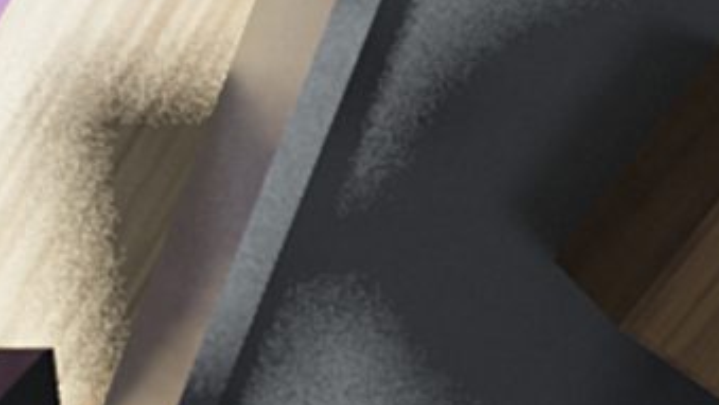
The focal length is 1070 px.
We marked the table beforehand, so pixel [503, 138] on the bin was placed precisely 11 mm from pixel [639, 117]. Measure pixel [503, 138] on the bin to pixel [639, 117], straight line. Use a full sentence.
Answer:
A straight line from pixel [503, 138] on the bin to pixel [639, 117] would be 11 mm long.
